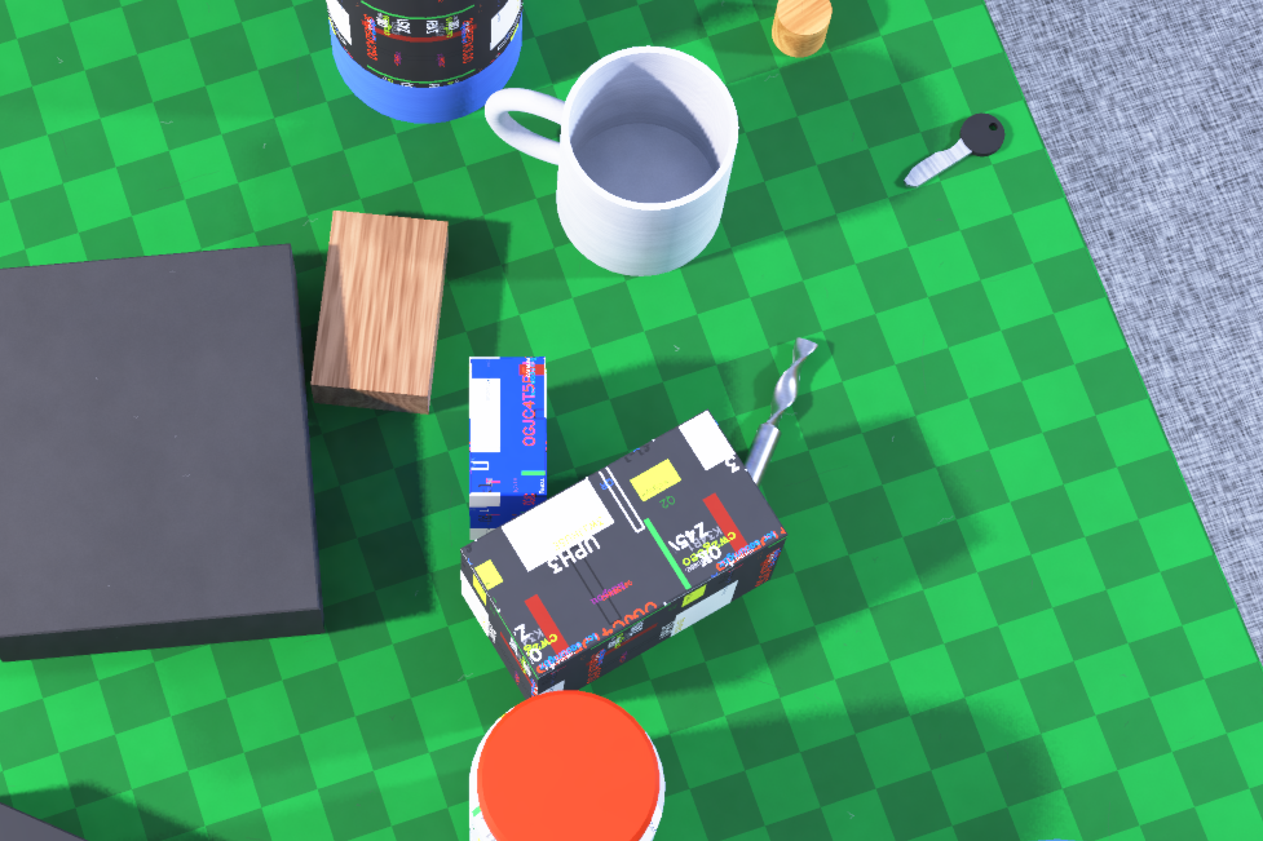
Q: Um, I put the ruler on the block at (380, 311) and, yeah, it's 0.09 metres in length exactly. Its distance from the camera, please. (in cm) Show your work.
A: Physical size ≈ 9.0 cm (from the question)
Edges: (368, 407), (391, 216)
Size in the image = √((391 − 368)² + (407 − 216)²) = 192 px
Focal length ≈ 2890 px
Distance from the camera = focal length × physical size ÷ size in the image = 2890 × 9.0 ÷ 192 = 135.5 cm
